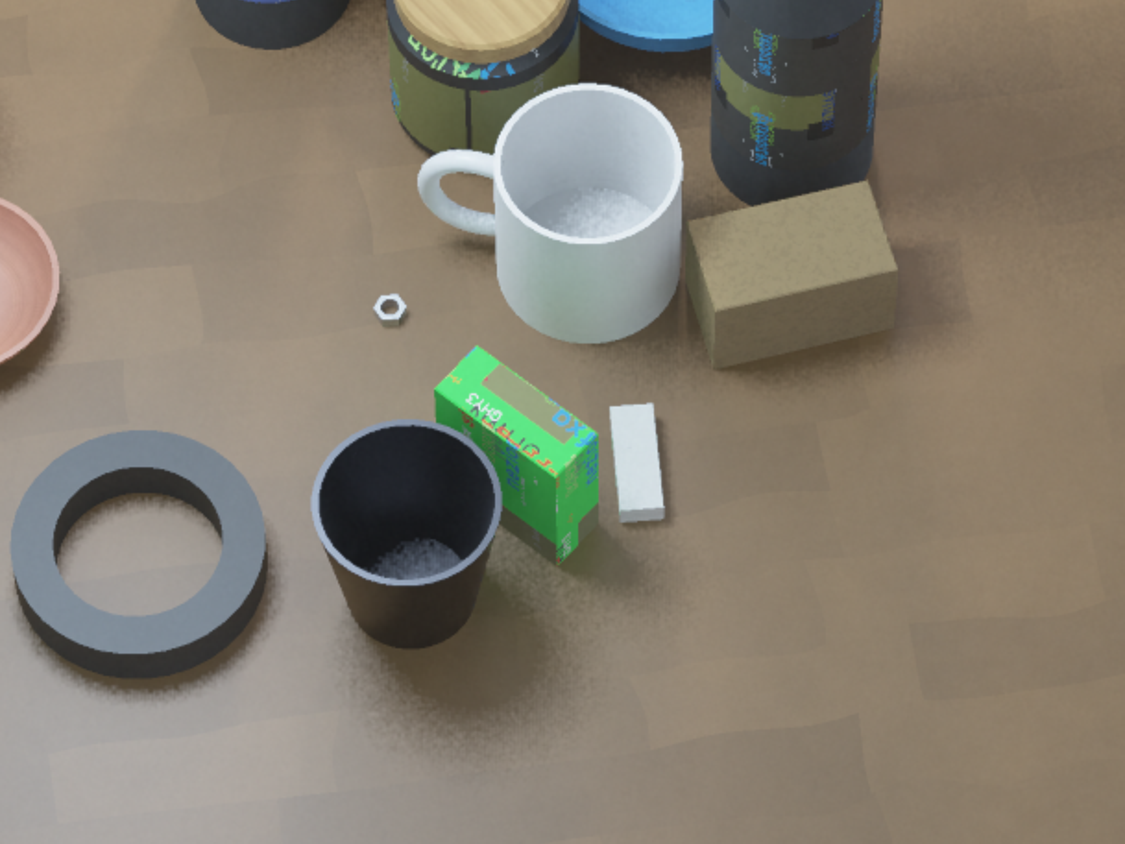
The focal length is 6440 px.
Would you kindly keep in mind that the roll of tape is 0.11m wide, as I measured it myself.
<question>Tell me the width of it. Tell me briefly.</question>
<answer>0.11m</answer>
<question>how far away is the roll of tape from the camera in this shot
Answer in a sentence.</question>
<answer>That's 2.76m.</answer>
